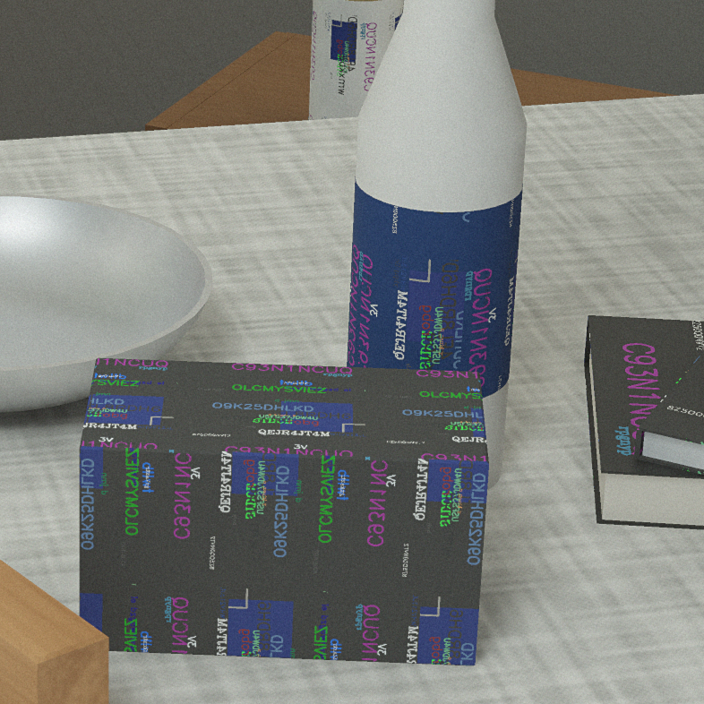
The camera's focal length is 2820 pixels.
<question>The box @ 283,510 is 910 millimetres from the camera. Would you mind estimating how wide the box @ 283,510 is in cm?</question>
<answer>13.1 cm</answer>
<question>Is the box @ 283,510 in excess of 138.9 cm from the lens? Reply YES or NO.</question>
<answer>NO</answer>
